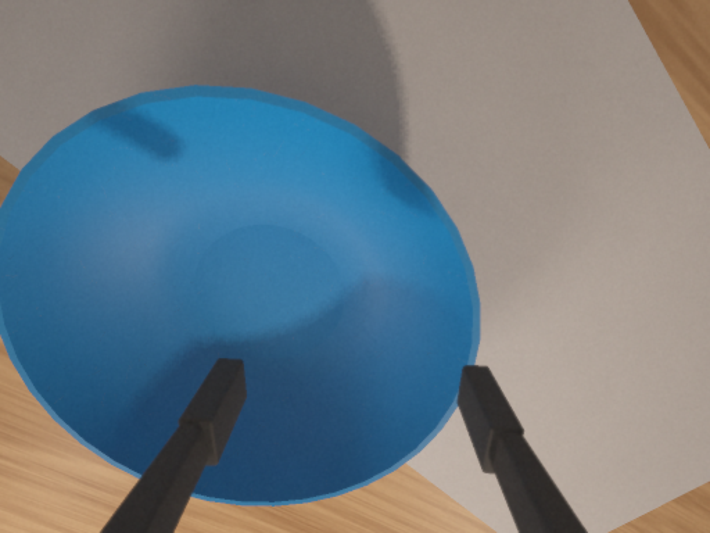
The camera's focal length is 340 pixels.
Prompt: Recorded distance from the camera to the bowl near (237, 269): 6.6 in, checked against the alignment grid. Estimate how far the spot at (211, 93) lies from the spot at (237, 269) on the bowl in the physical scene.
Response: ~3.4 in

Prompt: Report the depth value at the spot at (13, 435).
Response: ~8.3 in

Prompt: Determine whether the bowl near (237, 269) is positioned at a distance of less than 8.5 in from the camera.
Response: Yes

